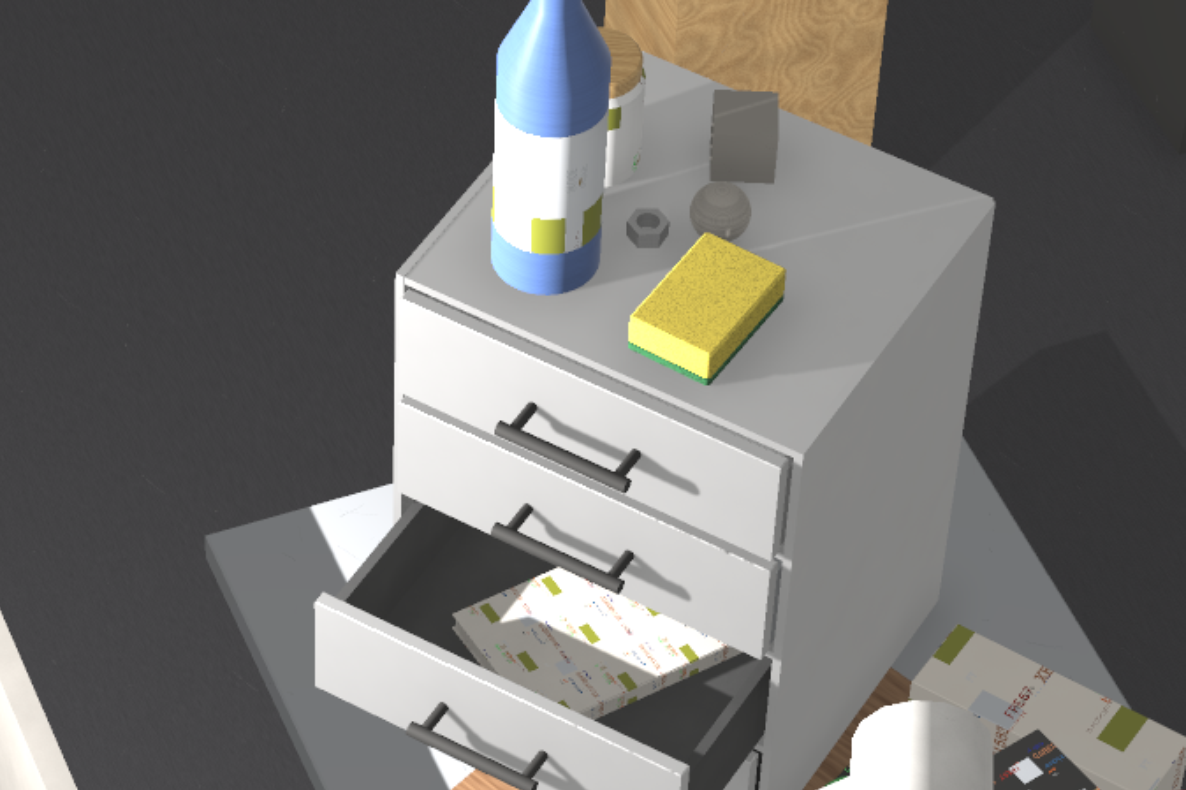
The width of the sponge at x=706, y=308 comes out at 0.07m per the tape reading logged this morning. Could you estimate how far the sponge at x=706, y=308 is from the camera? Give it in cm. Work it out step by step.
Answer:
Physical span ≈ 7.0 cm (given)
Opposite edges: (668, 275), (745, 342)
Span in pixels = √((745 − 668)² + (342 − 275)²) = 102 px
Focal length ≈ 4840 px
Depth = focal length × physical span / span in pixels = 4840 × 7.0 / 102 = 332.2 cm
